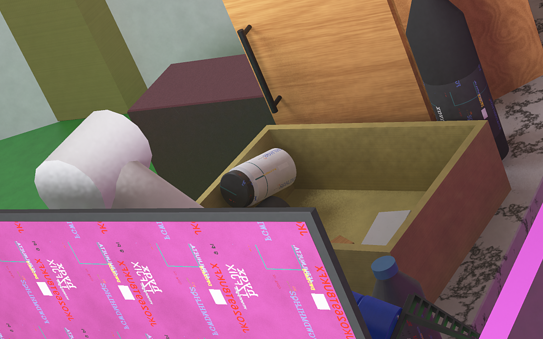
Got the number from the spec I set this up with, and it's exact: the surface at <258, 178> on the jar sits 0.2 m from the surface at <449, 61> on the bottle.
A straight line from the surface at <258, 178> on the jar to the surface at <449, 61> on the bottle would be 0.2 m long.
